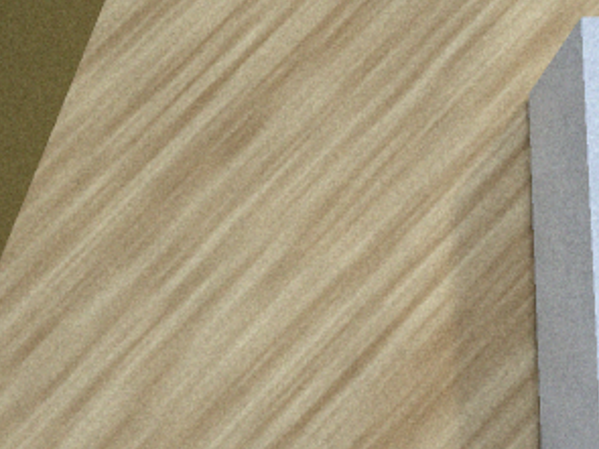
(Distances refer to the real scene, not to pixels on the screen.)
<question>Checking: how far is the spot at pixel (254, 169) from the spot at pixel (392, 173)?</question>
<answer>0.027 m</answer>
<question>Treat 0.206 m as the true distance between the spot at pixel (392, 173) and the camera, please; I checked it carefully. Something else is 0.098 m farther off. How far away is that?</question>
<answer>0.304 m</answer>
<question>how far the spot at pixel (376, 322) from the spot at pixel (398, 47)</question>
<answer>0.055 m</answer>
